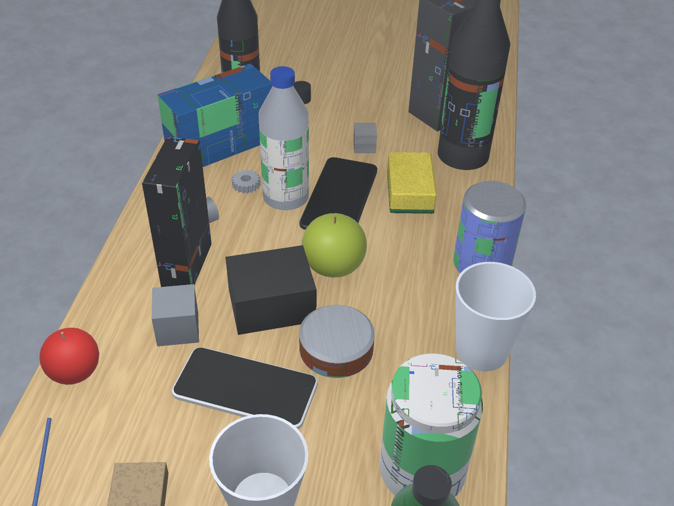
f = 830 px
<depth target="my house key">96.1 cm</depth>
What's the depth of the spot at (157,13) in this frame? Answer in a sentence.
The spot at (157,13) has a depth from the camera of 296.5 cm.
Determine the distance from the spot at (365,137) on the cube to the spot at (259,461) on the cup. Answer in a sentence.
The direct distance between the spot at (365,137) on the cube and the spot at (259,461) on the cup works out to 54.4 cm.
